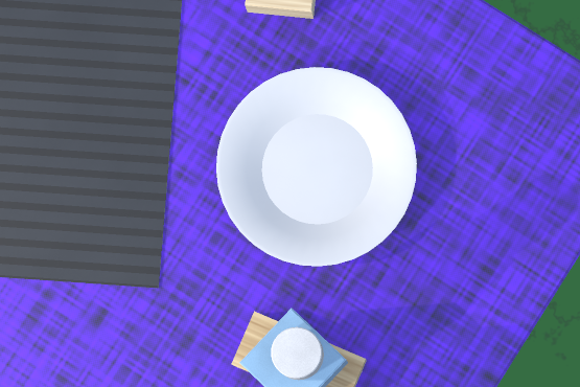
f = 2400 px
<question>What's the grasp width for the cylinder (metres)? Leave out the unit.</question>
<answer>0.04</answer>
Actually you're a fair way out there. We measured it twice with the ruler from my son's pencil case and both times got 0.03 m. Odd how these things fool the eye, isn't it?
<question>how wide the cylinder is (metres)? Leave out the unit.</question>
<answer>0.03</answer>
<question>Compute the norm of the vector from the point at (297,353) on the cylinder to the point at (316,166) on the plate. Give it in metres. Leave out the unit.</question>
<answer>0.15</answer>
